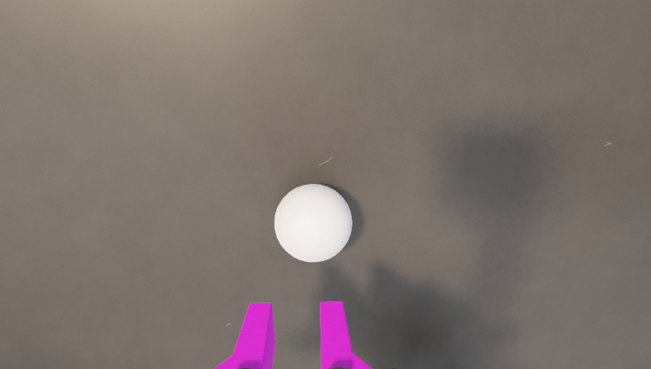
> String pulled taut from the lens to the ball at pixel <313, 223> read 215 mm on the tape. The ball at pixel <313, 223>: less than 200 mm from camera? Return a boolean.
false
